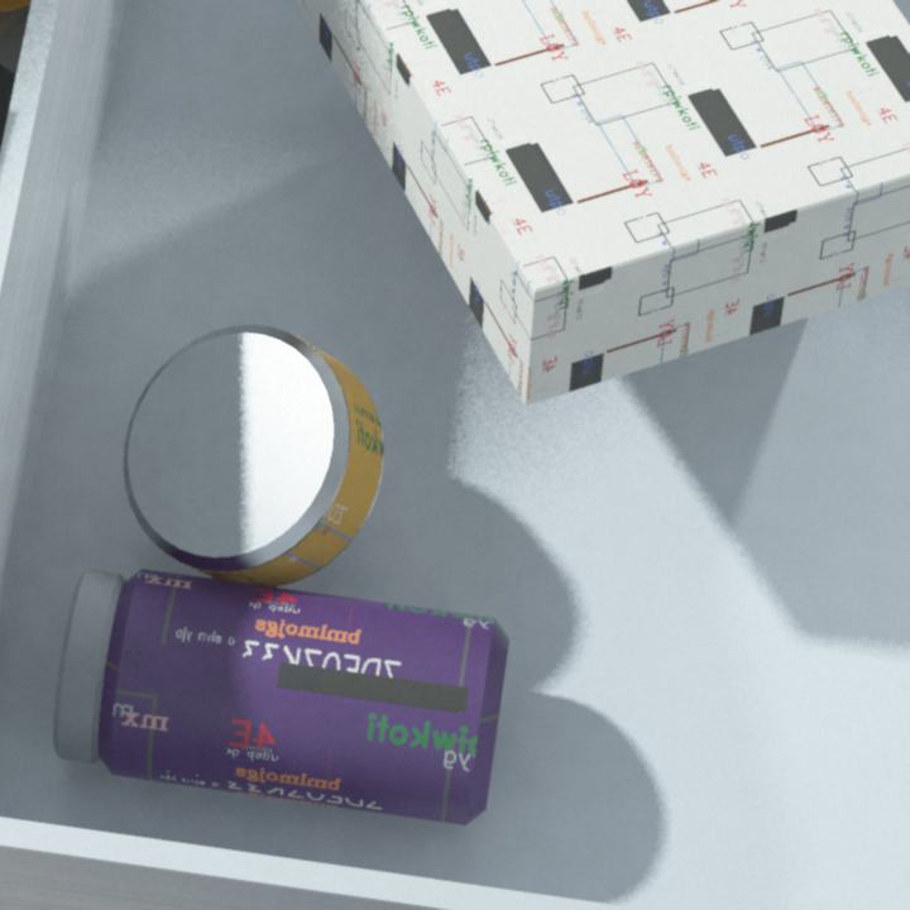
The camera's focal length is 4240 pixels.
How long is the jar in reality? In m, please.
0.14 meters

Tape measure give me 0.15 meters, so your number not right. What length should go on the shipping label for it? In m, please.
0.15 meters

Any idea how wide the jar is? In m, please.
0.07 meters

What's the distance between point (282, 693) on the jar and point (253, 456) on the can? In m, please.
0.08 meters

